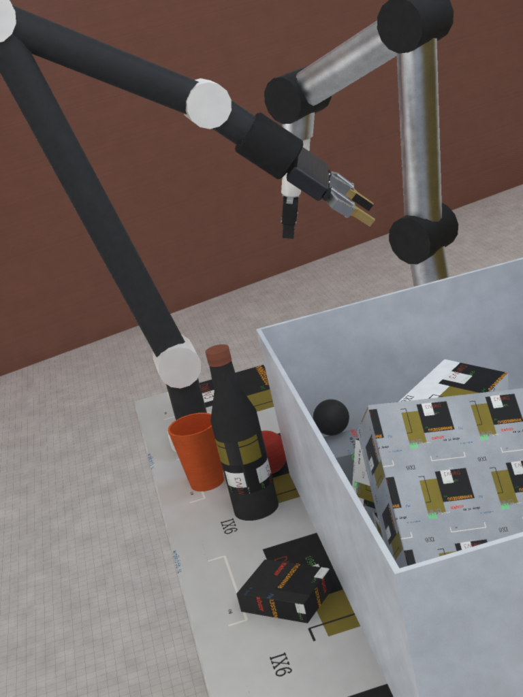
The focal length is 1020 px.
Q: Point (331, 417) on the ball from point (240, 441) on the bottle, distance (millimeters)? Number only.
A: 120
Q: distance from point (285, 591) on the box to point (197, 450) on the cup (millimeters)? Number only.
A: 319
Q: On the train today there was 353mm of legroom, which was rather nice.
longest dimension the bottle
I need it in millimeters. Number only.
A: 236
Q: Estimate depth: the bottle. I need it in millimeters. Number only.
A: 1282
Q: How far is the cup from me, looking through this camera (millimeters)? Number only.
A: 1392
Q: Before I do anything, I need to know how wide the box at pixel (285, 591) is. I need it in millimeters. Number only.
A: 93
